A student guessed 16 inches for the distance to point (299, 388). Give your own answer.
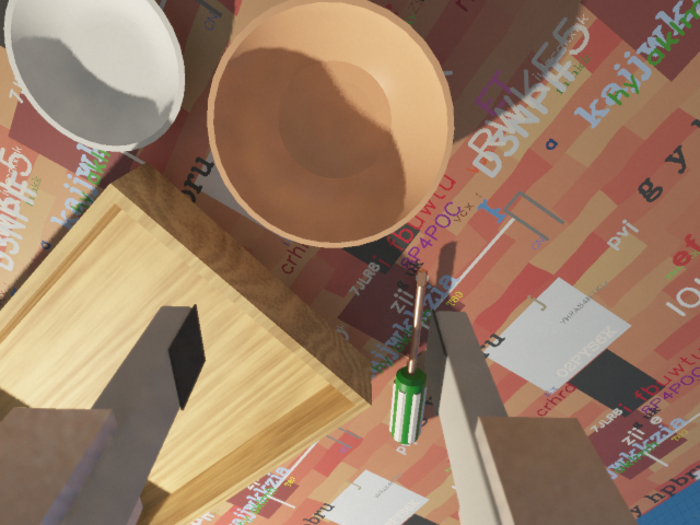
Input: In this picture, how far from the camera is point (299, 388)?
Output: 13.2 inches
